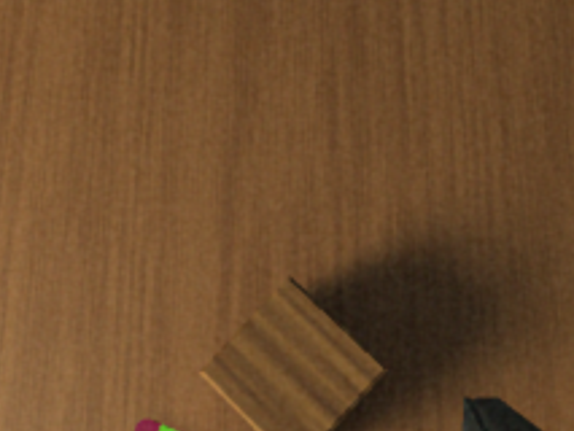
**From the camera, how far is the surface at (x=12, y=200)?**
About 0.261m

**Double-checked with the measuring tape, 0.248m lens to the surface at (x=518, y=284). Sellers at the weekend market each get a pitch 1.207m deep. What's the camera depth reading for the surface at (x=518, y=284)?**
0.248m

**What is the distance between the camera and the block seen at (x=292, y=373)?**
About 0.213m

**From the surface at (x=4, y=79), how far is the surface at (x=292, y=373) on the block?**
About 0.136m

